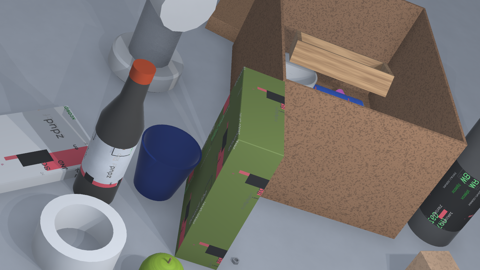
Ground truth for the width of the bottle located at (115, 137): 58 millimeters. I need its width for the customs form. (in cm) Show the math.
Physical size ≈ 5.8 cm (given)
There's nothing to calculate: the width is 5.8 cm.
